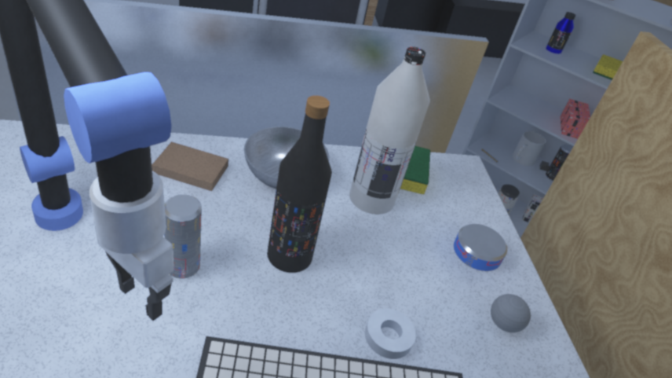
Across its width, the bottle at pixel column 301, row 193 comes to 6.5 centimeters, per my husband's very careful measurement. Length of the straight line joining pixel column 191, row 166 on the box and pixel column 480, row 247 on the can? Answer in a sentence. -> It comes to 47.9 centimeters.
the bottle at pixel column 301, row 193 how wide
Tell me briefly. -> 6.5 centimeters, going by the figure you gave.
